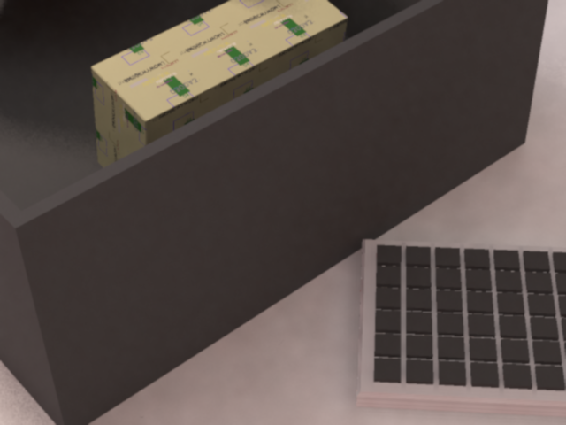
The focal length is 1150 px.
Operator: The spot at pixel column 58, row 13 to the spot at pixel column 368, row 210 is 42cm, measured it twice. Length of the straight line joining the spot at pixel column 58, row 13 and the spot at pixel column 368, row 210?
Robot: 42cm.
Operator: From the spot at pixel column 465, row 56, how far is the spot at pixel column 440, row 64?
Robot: 2.7cm.
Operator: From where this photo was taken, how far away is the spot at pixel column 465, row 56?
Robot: 82.6cm.
